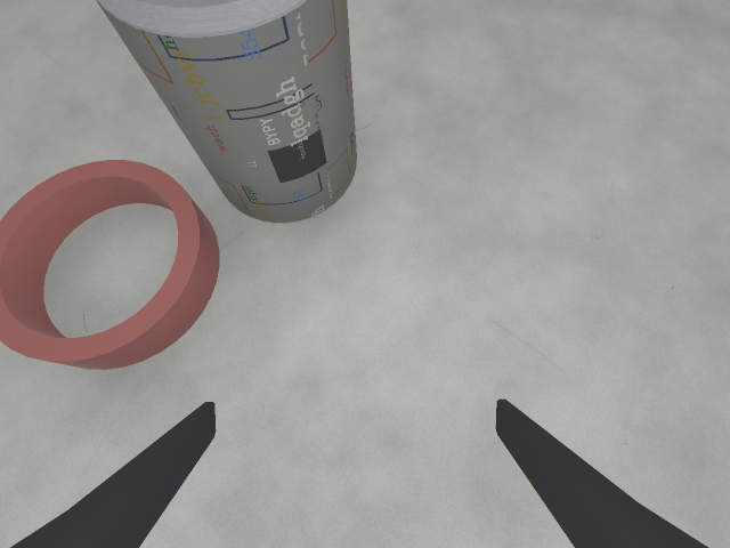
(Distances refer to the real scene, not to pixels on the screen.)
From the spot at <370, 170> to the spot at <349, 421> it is 126 mm.
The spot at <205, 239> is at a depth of 180 mm.
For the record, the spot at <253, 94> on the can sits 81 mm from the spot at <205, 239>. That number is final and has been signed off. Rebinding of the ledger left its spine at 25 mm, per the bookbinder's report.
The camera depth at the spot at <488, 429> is 166 mm.
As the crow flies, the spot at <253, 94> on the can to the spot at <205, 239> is 81 mm.
